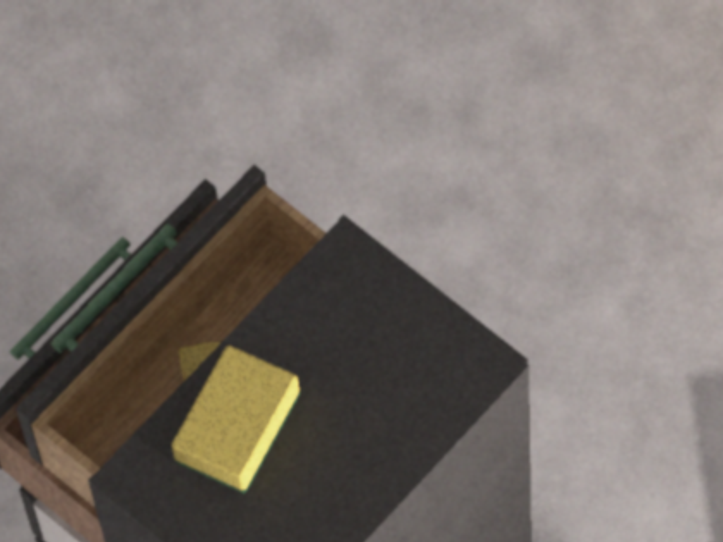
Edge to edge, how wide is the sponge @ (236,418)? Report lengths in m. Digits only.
0.06
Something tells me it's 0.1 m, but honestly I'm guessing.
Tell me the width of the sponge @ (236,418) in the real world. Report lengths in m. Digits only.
0.06
